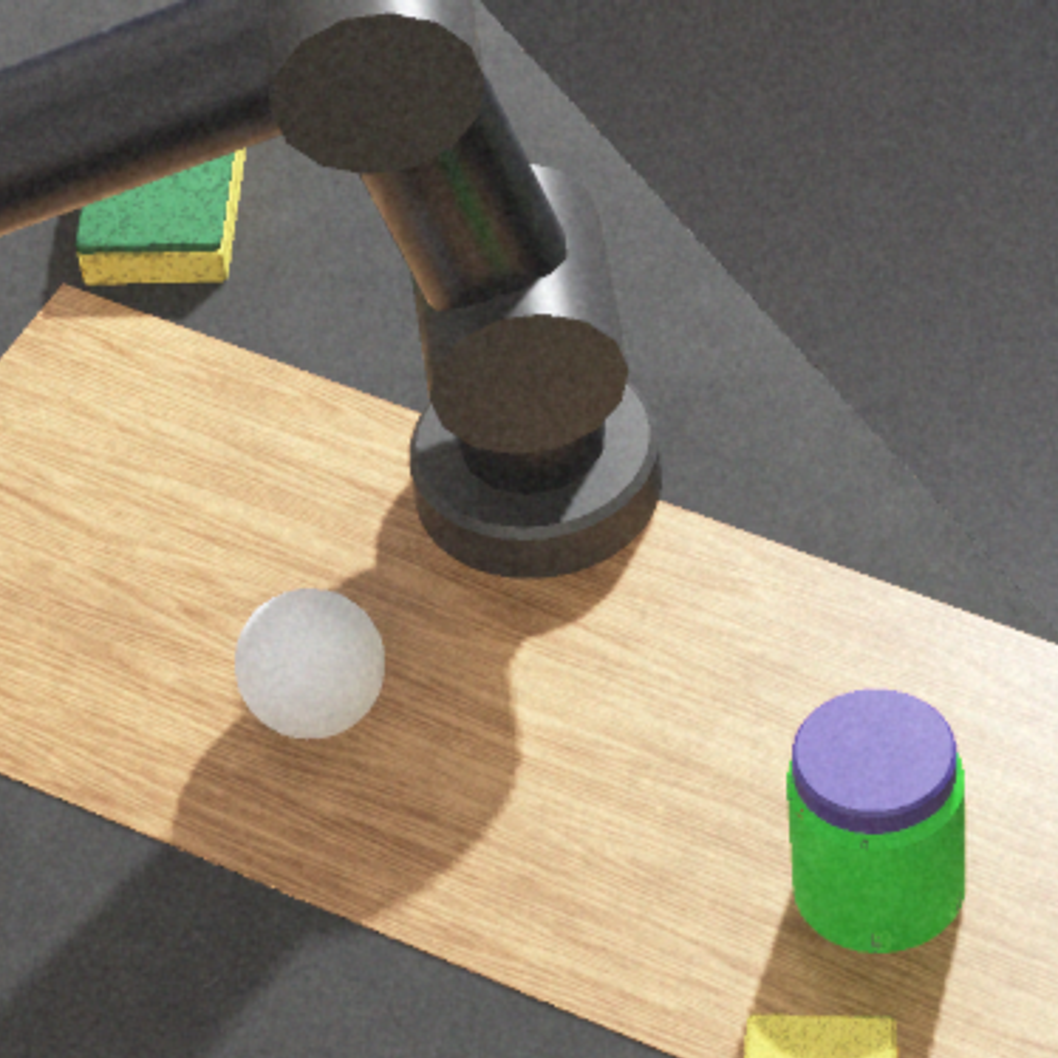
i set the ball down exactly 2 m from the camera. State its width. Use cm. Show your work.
Distance from the camera ≈ 200.0 cm (your figure)
Endpoints: (236, 663), (383, 663)
Size in the image = 383 - 236 = 147 px
Focal length ≈ 4540 px
Actual size = distance from the camera × size in the image / focal length = 200.0 × 147 / 4540 = 6.5 cm
